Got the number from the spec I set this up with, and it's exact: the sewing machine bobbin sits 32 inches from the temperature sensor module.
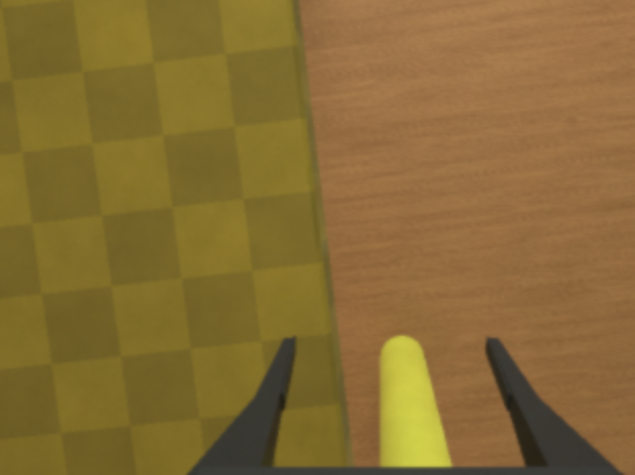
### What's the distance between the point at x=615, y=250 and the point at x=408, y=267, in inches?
17 inches

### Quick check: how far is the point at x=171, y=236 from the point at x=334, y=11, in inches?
35 inches

